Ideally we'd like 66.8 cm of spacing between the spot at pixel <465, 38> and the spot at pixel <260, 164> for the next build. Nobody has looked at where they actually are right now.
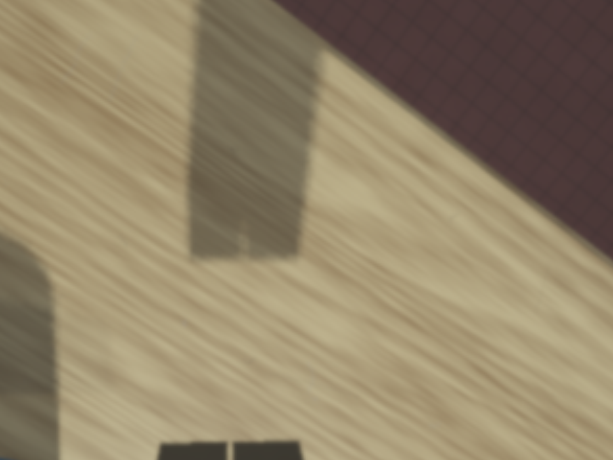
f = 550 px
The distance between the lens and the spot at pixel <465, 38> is 81.9 cm.
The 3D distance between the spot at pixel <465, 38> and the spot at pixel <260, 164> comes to 75.2 cm.
